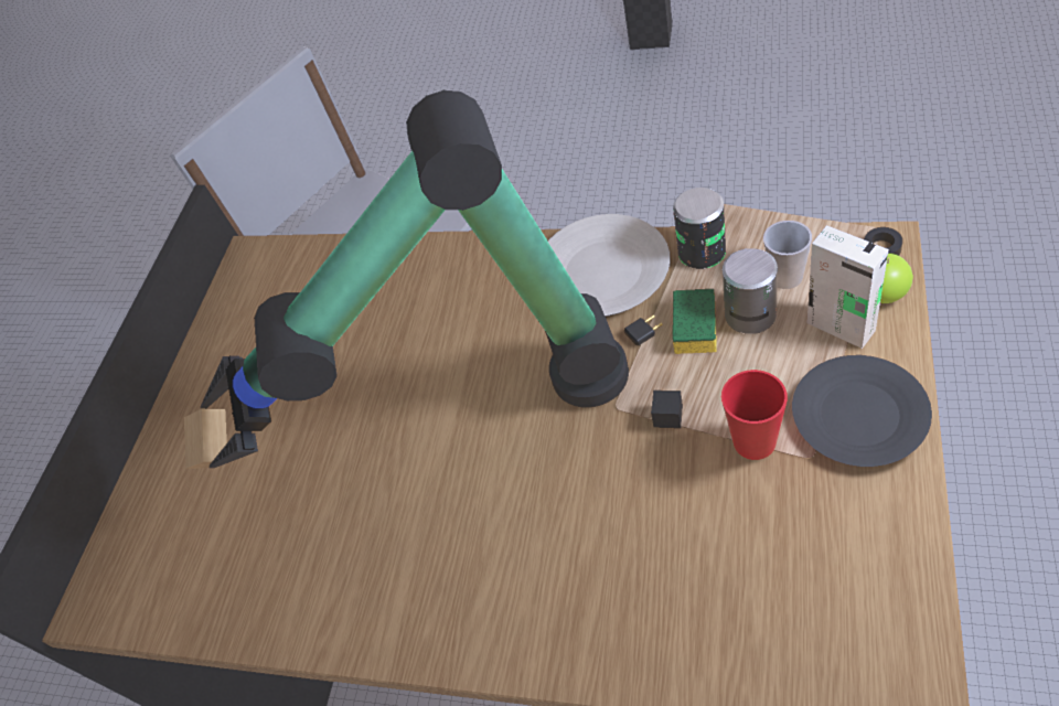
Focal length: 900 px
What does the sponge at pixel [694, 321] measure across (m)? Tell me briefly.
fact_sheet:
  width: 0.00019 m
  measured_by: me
0.00019 m can't be right. It looks like about 0.06 m.

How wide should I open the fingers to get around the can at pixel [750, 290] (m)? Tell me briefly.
About 0.07 m.

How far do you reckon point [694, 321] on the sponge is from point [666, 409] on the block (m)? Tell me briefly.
Around 0.15 m, point to point.

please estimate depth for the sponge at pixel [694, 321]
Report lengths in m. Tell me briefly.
About 1.3 m.

